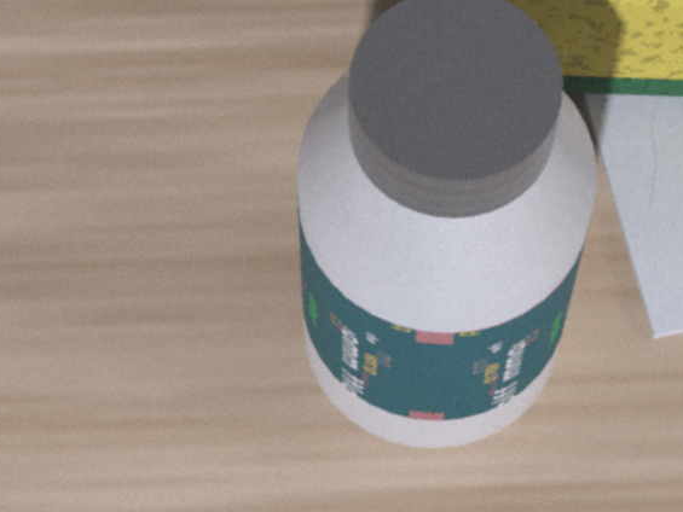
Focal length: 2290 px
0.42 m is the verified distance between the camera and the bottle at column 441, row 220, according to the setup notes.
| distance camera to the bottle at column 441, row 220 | 0.42 m |
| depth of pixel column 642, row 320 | 0.524 m |
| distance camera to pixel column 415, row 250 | 0.426 m |
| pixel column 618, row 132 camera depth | 0.539 m |
